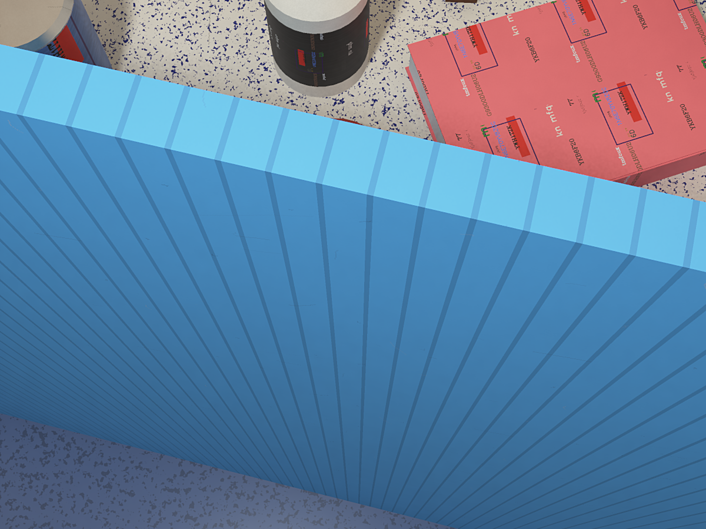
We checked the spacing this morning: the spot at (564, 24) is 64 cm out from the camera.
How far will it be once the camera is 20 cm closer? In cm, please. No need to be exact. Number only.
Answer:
44
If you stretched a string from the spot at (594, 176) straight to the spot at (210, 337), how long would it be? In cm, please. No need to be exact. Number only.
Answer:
25
